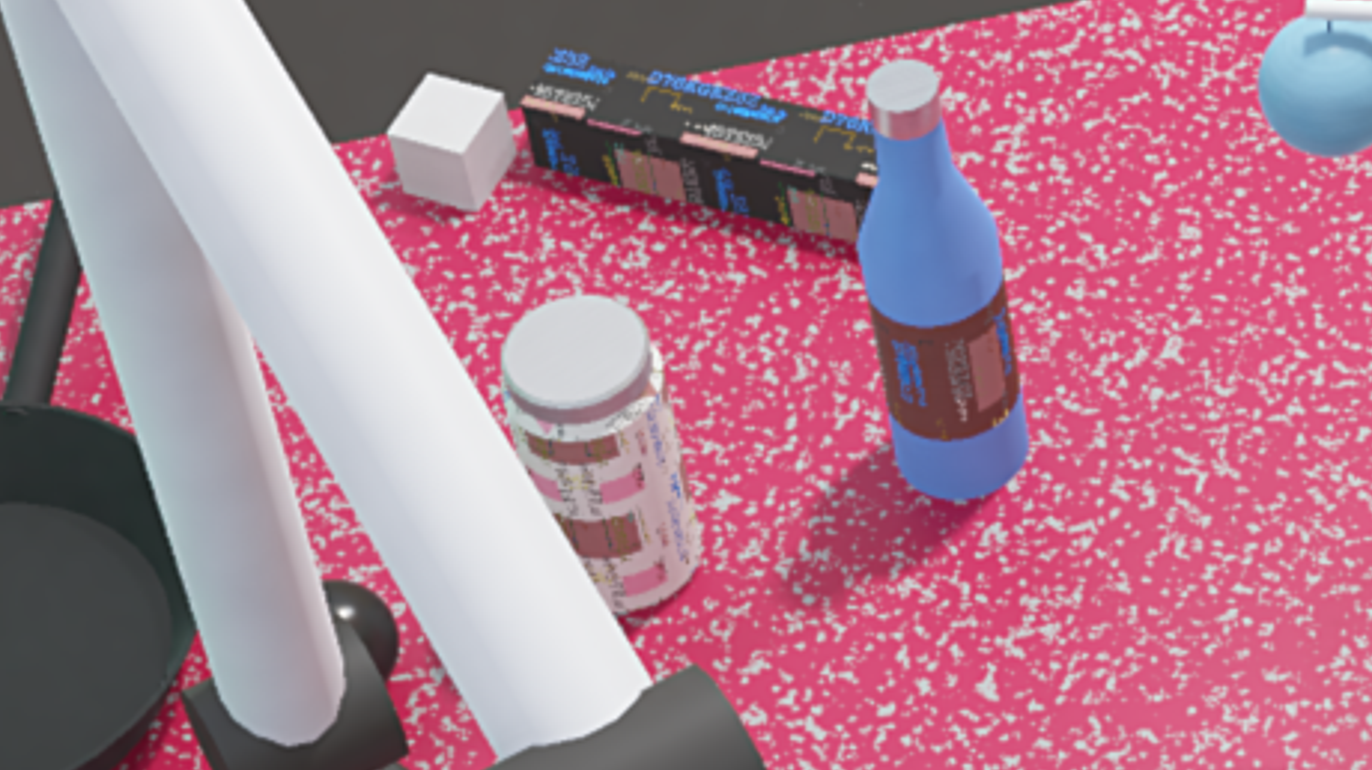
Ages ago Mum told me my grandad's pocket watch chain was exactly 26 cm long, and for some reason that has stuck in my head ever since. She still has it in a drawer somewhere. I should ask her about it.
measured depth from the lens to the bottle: 223 cm
